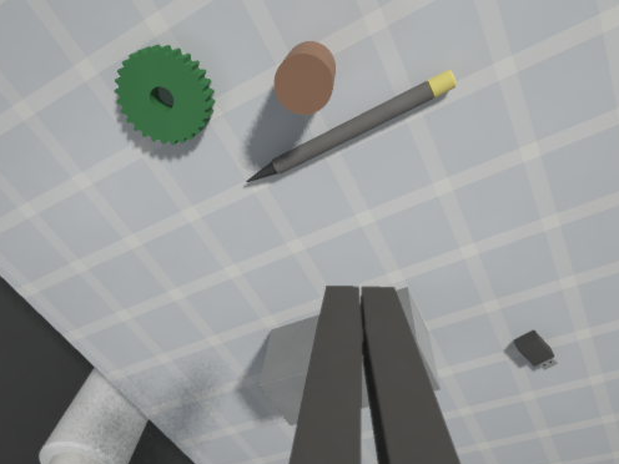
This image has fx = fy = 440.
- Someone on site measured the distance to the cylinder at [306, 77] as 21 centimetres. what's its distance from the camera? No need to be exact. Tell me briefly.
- The answer is 21 centimetres.
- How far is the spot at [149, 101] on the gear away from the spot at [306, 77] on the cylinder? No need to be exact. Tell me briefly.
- 10 centimetres
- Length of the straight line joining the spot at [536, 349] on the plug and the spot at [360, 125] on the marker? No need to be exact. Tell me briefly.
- It comes to 22 centimetres.
